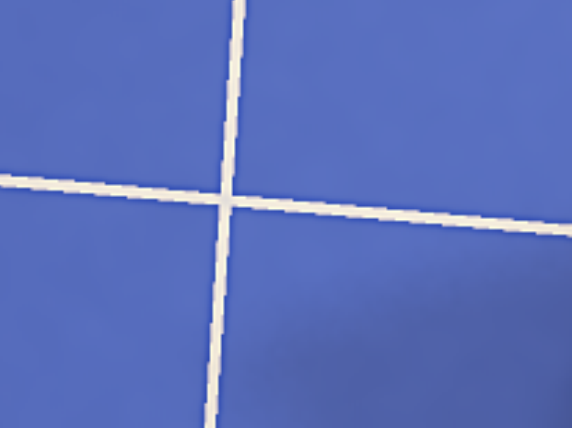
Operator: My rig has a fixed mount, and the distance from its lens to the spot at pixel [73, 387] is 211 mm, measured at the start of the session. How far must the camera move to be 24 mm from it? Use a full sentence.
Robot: Going by the figure you gave, it's 187 mm.
